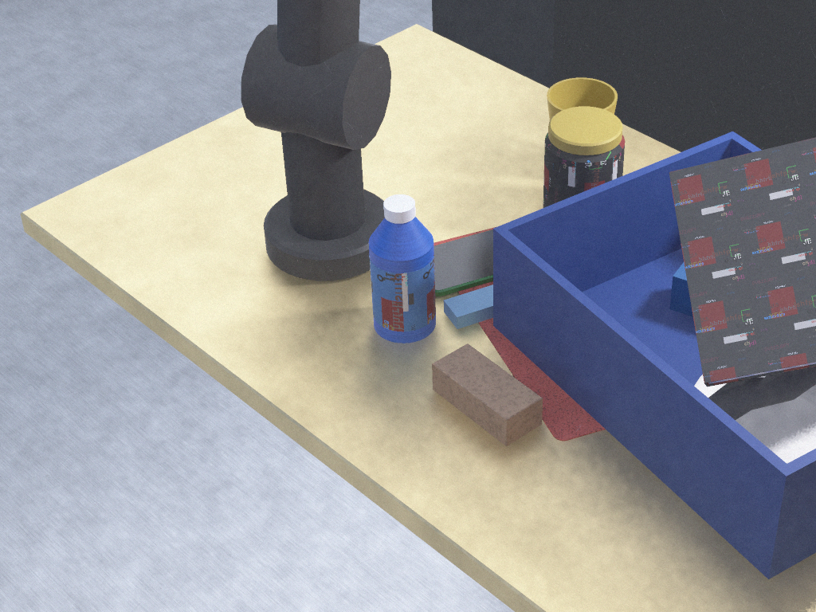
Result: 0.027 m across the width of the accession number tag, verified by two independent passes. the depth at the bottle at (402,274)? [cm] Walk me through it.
Actual size: about 6.1 cm
Opposite edges: (370, 269), (433, 267)
Apparent size = sqrt((433 - 370)^2 + (269 - 267)^2) = 63 px
Focal length: about 1520 px
Depth = focal length * actual size / apparent size = 1520 * 6.1 / 63 = 147.2 cm
